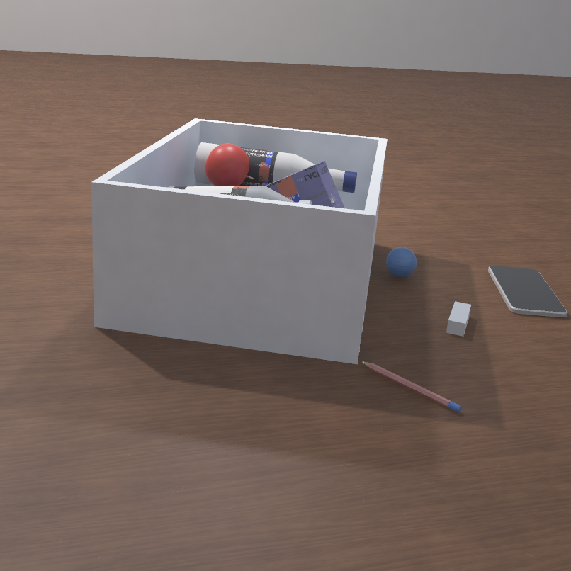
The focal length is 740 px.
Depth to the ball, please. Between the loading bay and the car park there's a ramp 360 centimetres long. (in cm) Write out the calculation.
Physical size: about 4.1 cm
Endpoints: (386, 262), (416, 262)
Size in the image = 416 - 386 = 30 px
Depth = focal length * physical size / size in the image = 740 * 4.1 / 30 = 101.1 cm
